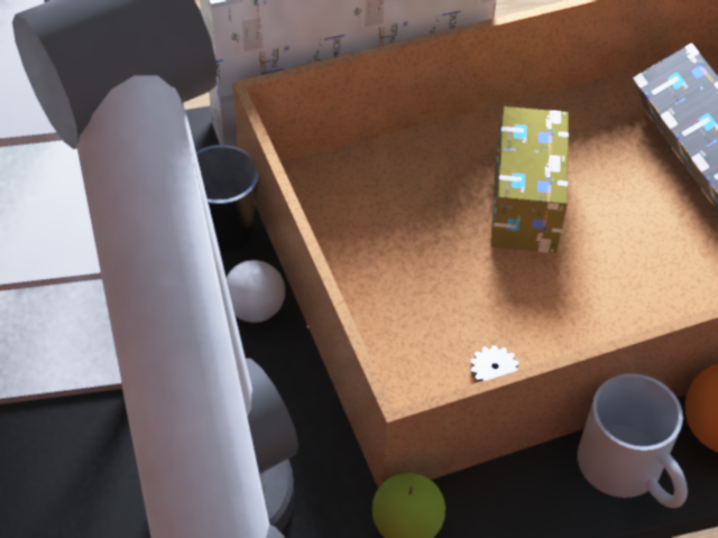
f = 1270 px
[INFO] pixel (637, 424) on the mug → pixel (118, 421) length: 45.5 cm
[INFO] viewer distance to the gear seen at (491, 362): 115.1 cm
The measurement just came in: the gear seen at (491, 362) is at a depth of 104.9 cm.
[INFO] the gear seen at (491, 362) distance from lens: 104.9 cm
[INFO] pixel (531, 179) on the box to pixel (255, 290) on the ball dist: 25.6 cm
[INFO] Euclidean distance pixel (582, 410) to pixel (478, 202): 25 cm
